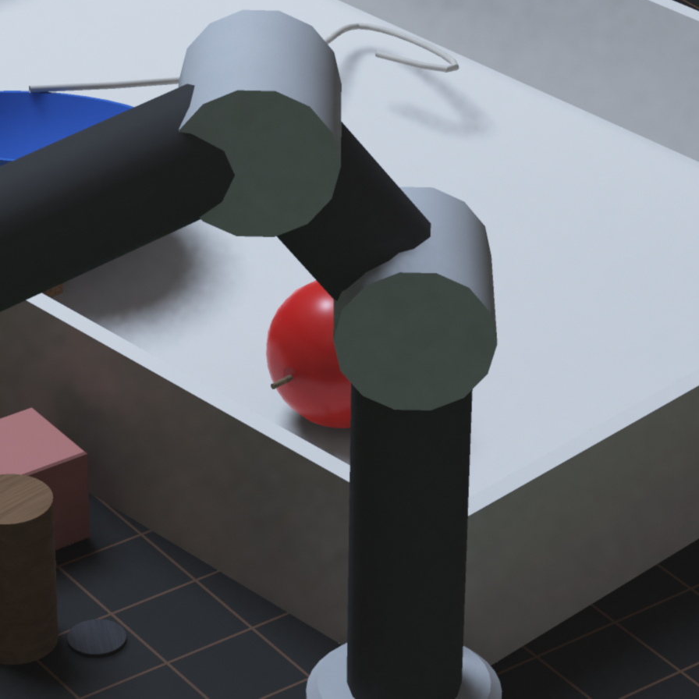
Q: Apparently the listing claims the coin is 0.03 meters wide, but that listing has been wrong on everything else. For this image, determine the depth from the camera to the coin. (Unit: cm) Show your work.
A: Actual span ≈ 2.2 cm
Edge pixels: (67, 638), (126, 638)
Apparent span = 126 - 67 = 59 px
Focal length ≈ 3410 px
Depth = focal length × actual span / apparent span = 3410 × 2.2 / 59 = 127.2 cm
